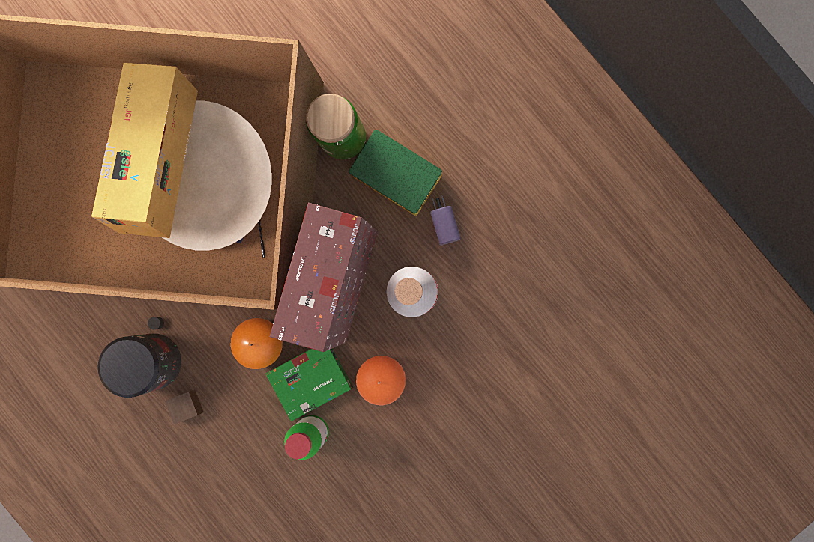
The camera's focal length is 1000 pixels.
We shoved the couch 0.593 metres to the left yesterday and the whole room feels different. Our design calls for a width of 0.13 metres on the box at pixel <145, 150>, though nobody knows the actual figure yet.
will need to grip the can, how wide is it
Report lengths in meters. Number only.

0.071

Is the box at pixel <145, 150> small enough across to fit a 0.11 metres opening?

yes

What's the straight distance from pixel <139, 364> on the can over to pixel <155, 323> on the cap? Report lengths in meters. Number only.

0.104

